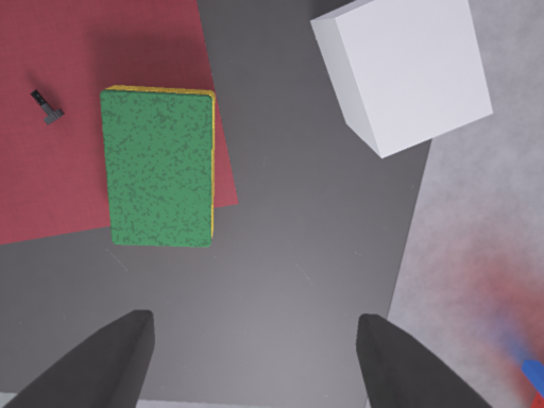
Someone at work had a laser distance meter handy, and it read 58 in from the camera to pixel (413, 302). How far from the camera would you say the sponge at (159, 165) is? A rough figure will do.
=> roughly 12 in
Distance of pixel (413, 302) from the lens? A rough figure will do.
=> 58 in
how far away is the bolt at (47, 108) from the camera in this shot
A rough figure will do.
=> roughly 12 in
